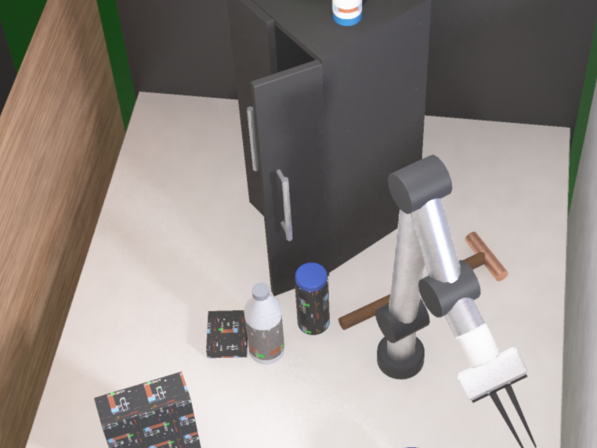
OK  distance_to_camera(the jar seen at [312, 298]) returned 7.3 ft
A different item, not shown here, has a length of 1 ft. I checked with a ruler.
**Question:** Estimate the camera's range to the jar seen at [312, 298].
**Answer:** 7.3 ft

